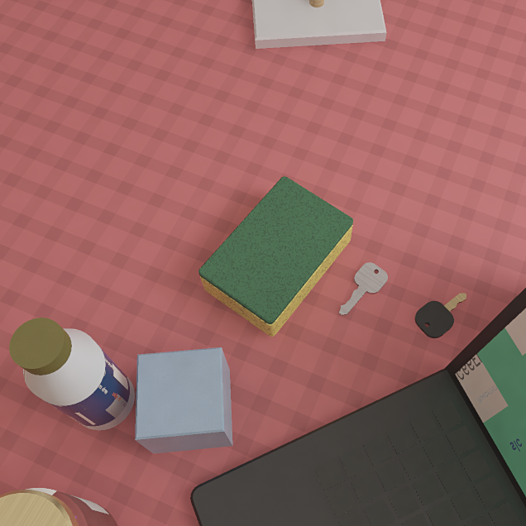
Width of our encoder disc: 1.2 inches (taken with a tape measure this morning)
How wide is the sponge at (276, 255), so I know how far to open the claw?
Roughly 3 inches
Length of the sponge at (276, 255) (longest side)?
Roughly 4.5 inches
